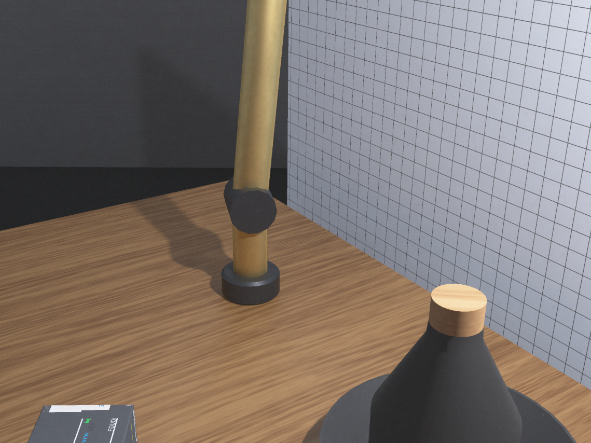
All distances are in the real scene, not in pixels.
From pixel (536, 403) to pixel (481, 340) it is 383 millimeters.
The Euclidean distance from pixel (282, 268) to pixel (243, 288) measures 122 millimeters.
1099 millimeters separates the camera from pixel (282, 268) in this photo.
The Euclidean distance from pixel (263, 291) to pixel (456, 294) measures 600 millimeters.
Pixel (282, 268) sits 1099 millimeters from the camera.
